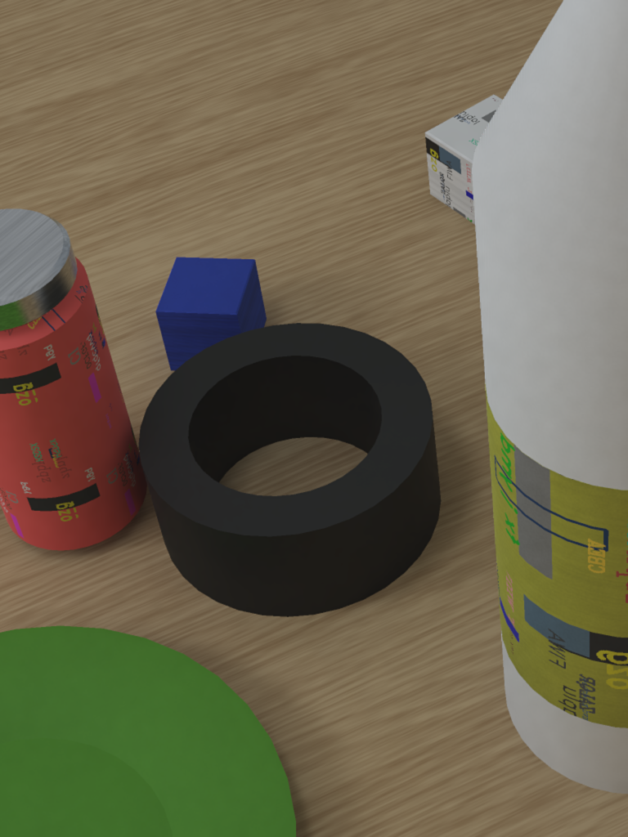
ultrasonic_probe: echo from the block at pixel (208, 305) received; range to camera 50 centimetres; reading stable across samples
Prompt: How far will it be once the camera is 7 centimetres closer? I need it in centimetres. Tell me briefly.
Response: That would be 43 centimetres.

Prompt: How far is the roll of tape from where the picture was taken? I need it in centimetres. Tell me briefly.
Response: 42 centimetres.

